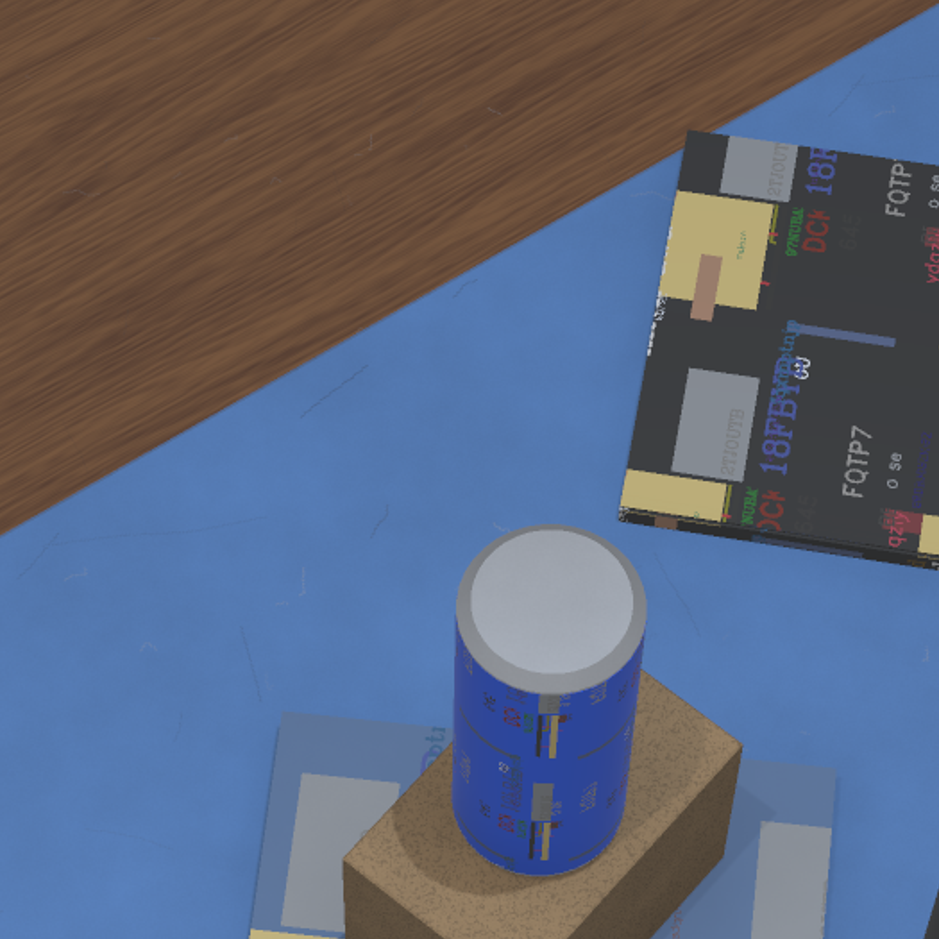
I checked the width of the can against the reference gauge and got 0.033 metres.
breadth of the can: 0.033 metres.
